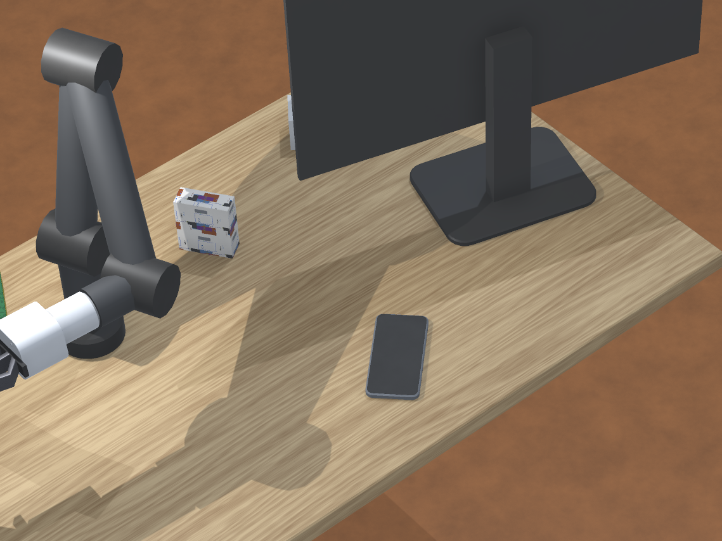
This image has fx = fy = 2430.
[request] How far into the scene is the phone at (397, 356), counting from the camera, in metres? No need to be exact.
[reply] ~3.1 m
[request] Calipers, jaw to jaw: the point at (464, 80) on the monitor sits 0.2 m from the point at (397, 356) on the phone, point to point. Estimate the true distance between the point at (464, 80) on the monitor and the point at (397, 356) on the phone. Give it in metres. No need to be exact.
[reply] 0.2 m
